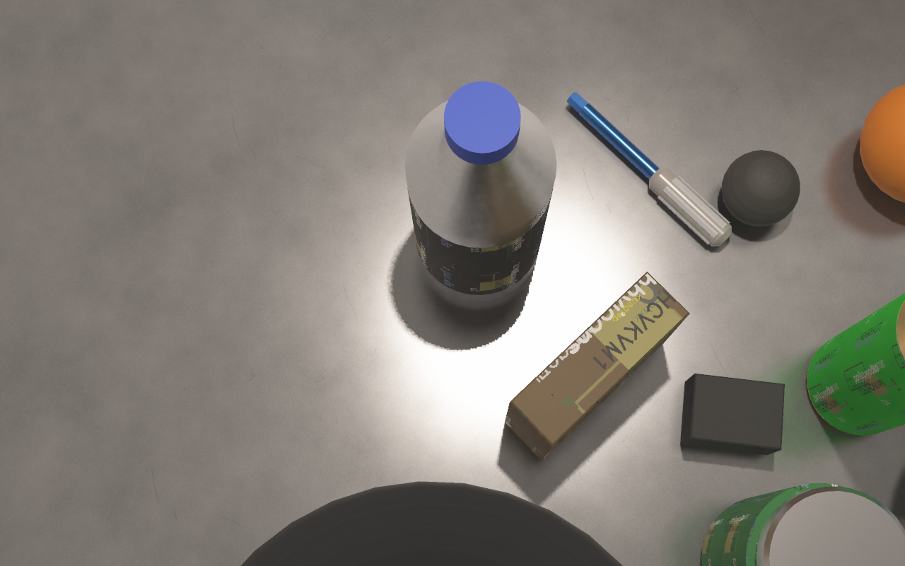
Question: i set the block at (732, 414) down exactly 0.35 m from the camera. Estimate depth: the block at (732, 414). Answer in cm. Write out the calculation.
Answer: Depth = 35.0 cm (from the question)
So the depth is 35.0 cm.
